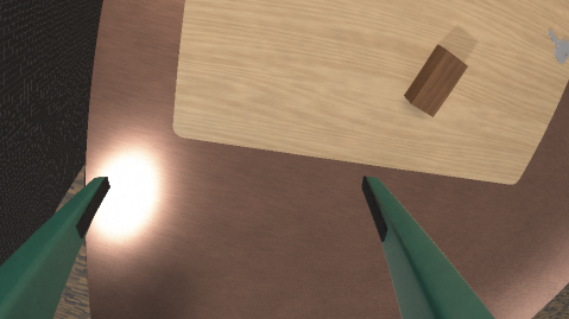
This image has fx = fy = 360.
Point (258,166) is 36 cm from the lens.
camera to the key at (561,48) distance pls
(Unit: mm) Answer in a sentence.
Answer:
That's 304 millimetres.
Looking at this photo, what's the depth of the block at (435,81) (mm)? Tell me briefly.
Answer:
301 millimetres.
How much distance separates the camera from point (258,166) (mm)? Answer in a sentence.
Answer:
The depth is 360 millimetres.
